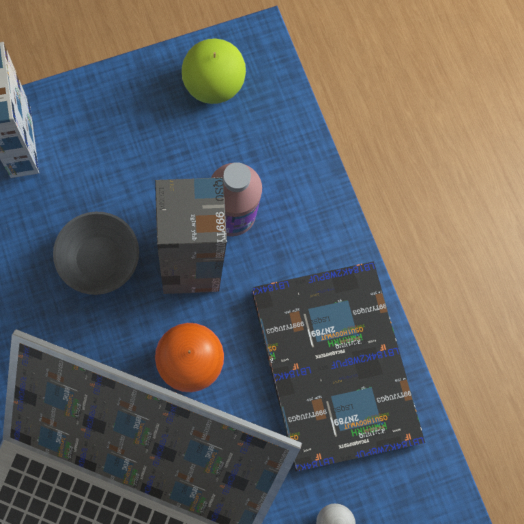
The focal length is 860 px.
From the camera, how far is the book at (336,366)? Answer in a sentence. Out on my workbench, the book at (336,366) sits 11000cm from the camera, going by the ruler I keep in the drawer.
About 100.3cm, going by the photo. Is 11000cm a typo?
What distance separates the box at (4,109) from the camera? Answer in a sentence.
The camera is 93.2cm from the box at (4,109).
